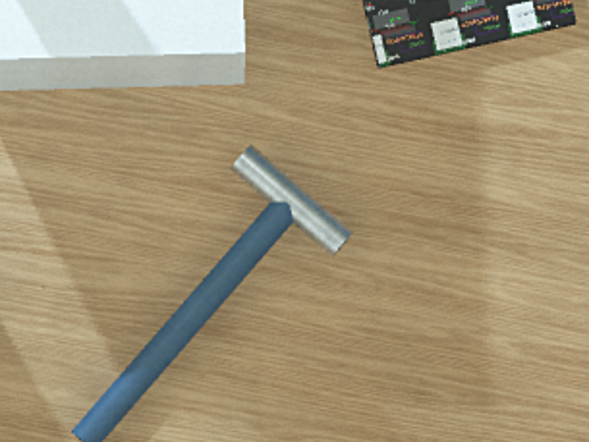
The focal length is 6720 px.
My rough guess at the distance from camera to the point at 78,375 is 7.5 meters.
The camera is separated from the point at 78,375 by 5.49 meters.
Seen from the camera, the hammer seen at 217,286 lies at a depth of 5.48 meters.
